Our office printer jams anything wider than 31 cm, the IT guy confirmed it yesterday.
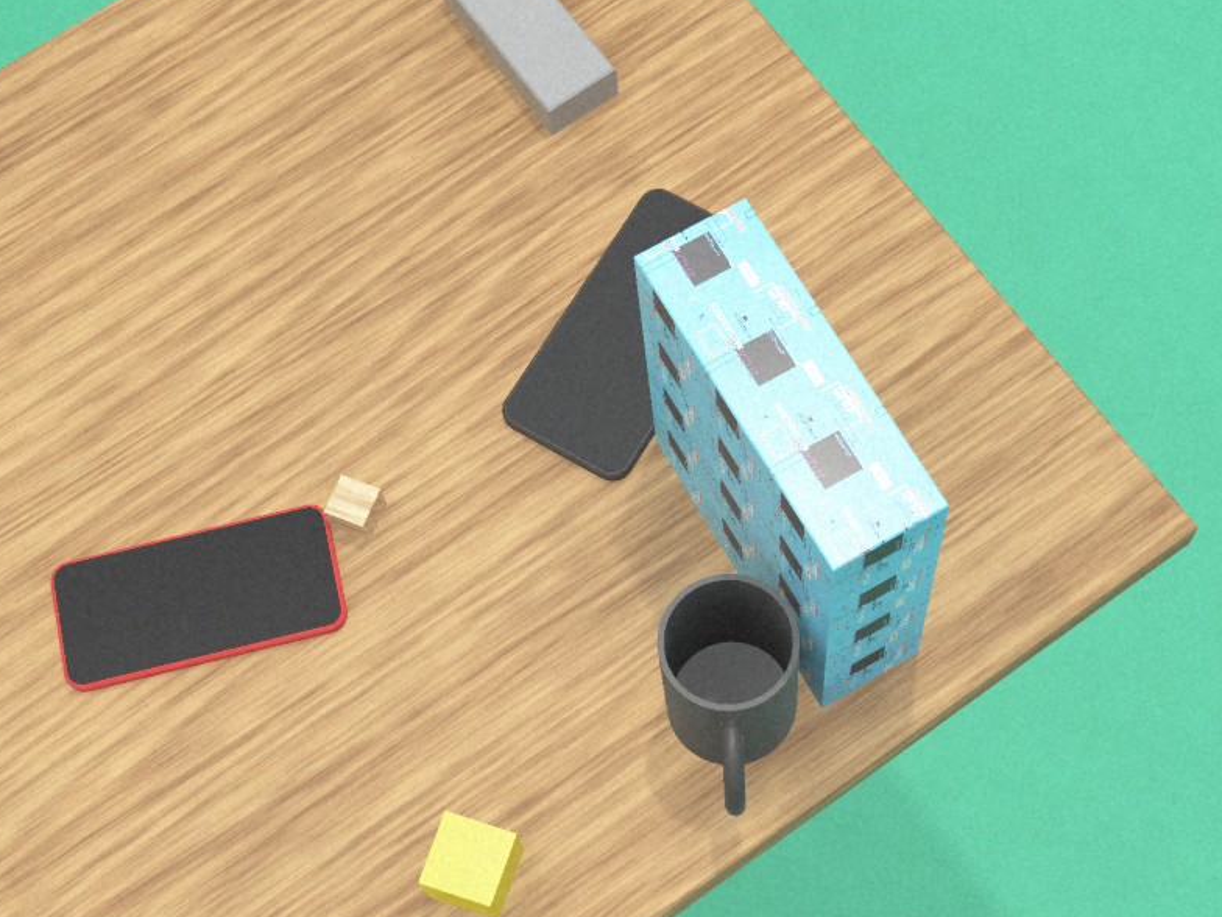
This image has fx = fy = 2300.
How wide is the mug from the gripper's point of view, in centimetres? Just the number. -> 6.2
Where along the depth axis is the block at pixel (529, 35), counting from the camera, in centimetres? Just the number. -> 126.4
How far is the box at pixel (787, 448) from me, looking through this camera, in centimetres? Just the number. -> 96.9
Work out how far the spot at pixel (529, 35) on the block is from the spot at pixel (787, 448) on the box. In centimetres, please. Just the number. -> 39.6
